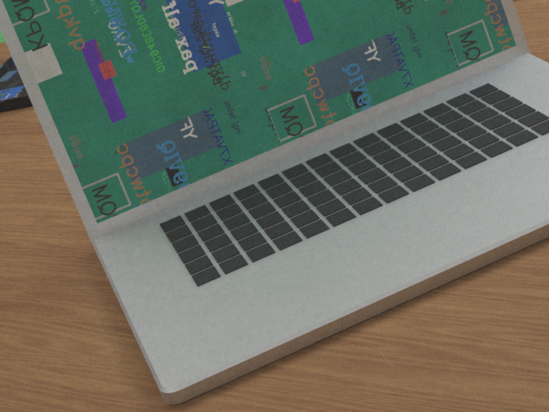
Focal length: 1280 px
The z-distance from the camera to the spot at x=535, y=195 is 77 centimetres.
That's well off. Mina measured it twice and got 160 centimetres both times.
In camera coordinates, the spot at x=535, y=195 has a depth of 160 centimetres.
